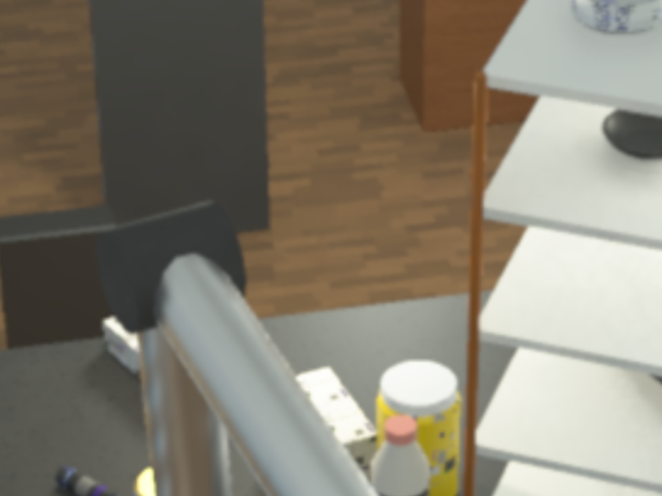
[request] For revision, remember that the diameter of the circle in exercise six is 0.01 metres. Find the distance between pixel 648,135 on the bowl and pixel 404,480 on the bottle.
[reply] 0.39 metres
